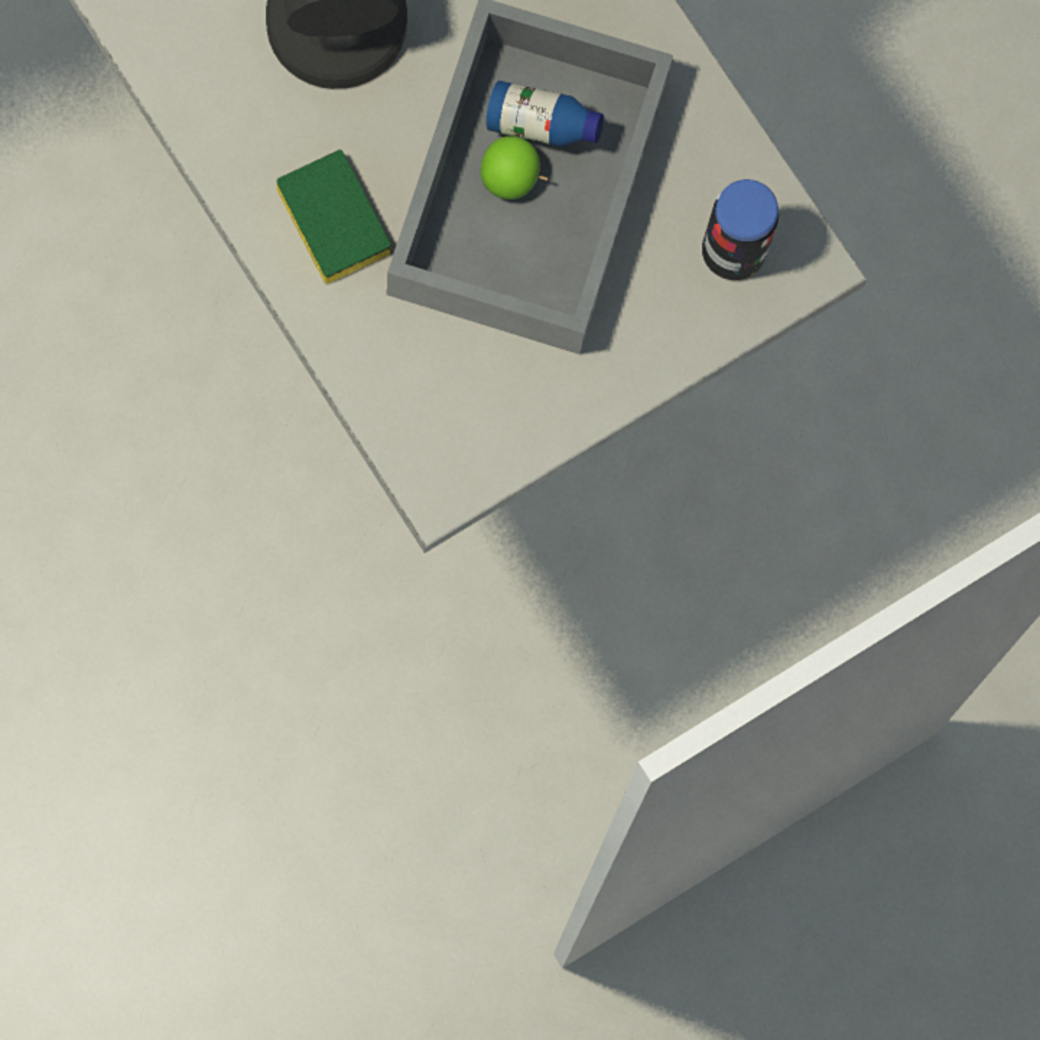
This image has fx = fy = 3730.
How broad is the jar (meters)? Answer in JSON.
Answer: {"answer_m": 0.06}
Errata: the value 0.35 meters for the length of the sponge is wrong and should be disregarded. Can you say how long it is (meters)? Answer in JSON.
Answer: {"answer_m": 0.12}
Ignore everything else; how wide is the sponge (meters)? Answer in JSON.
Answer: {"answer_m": 0.08}
